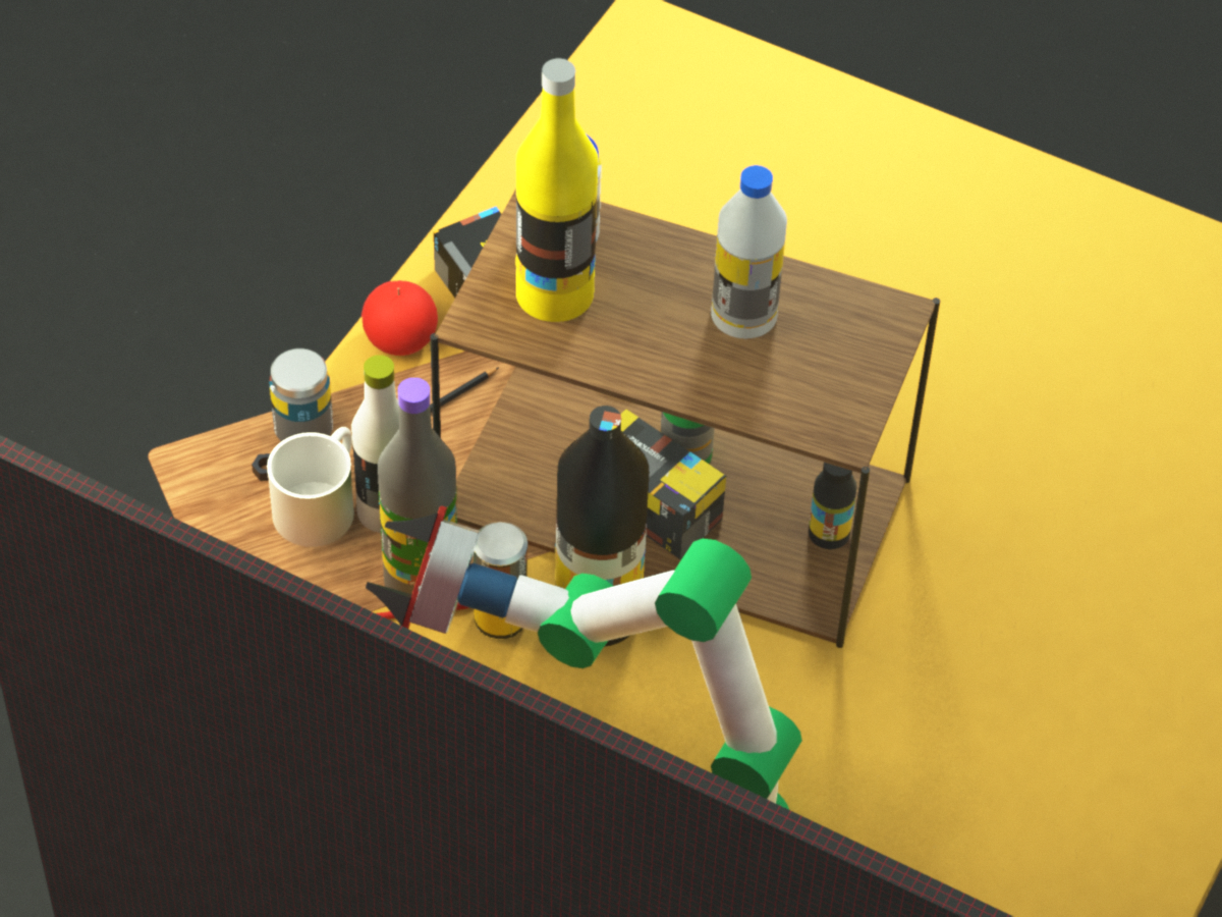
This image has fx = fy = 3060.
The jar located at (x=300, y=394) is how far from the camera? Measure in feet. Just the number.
10.3
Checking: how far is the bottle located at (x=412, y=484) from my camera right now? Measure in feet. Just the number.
9.6
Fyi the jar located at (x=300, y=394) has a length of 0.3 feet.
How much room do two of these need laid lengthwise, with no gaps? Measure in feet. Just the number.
0.6
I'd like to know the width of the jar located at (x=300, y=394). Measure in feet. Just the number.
0.2
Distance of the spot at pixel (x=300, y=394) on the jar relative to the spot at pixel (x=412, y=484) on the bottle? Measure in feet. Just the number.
0.9
